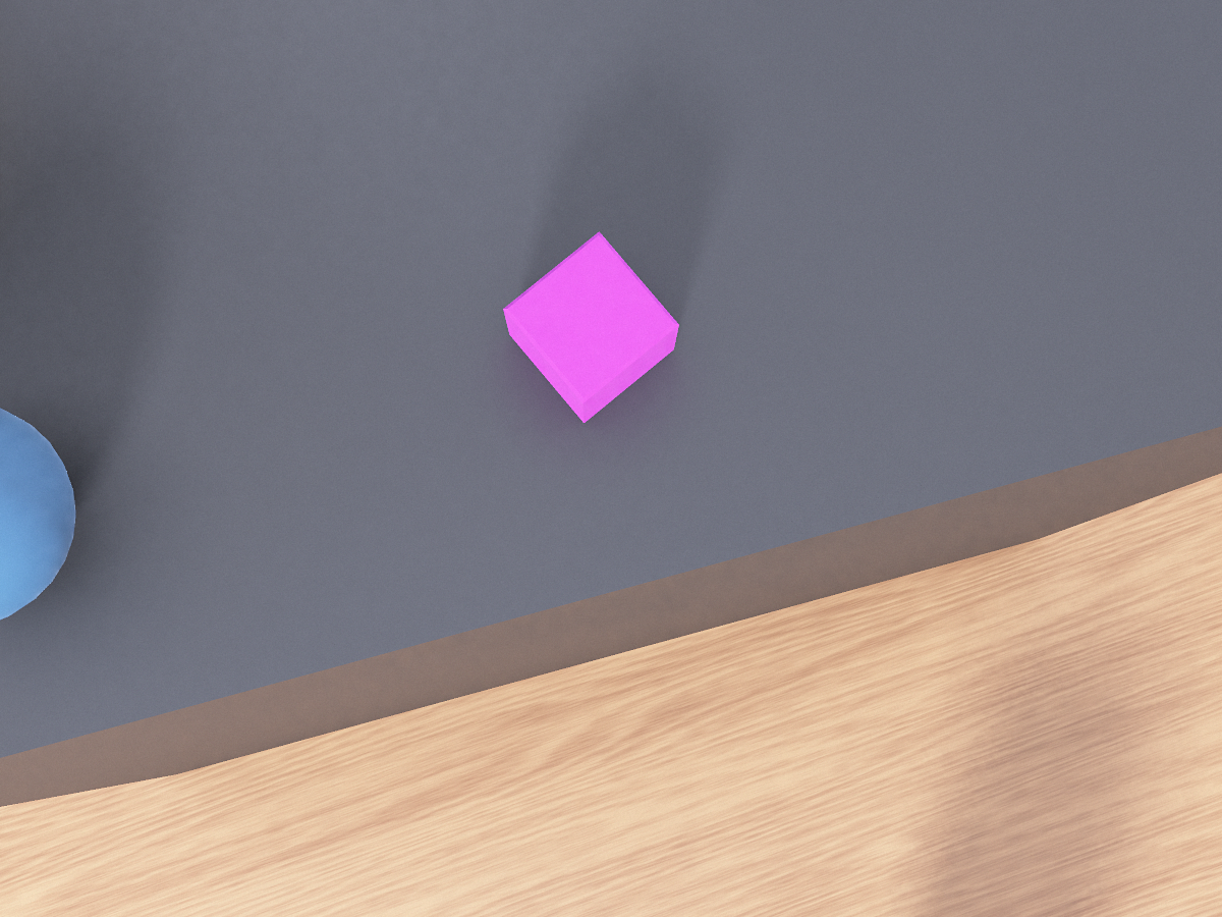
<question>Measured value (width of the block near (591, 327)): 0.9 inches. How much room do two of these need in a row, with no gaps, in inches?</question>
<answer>1.8</answer>
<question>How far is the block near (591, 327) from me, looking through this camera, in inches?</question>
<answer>10.8</answer>
